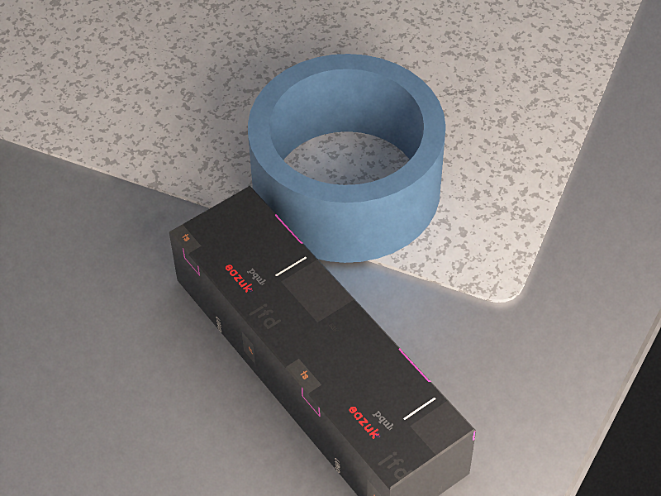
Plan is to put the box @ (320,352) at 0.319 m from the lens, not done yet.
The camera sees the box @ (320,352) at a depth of 0.612 m.
